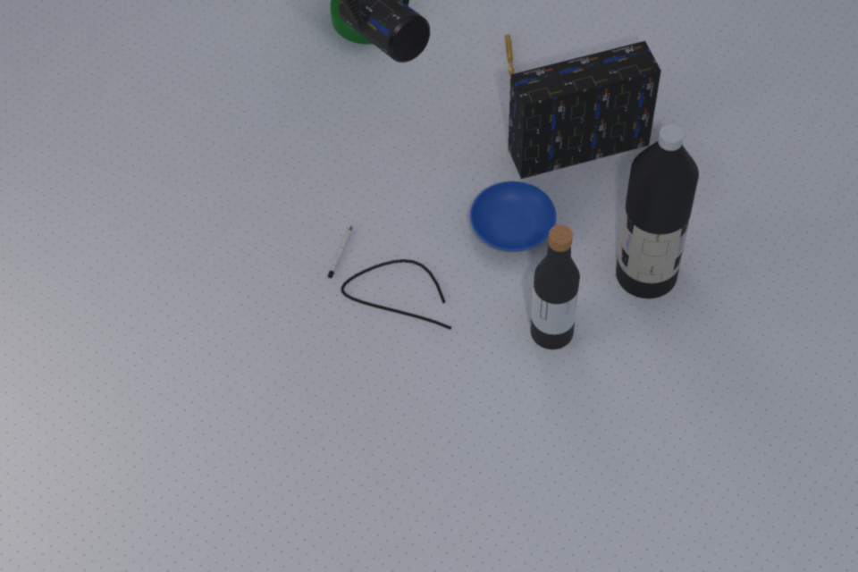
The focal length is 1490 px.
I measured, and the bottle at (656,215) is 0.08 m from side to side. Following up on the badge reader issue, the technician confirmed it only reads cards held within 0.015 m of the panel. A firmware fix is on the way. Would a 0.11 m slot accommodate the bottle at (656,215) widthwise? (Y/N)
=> Y
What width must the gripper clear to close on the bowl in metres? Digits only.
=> 0.12
